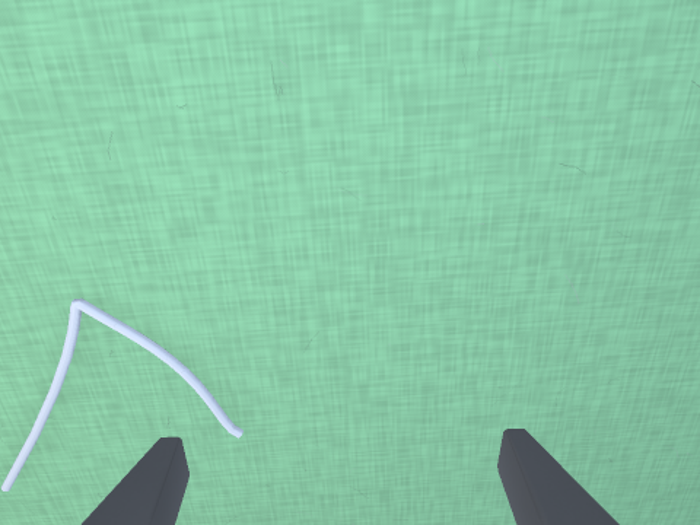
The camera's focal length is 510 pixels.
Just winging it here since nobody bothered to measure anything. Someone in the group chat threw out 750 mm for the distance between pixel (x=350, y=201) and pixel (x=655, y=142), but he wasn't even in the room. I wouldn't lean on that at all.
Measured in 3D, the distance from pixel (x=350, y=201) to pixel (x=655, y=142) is 113 mm.
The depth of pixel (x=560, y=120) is 181 mm.
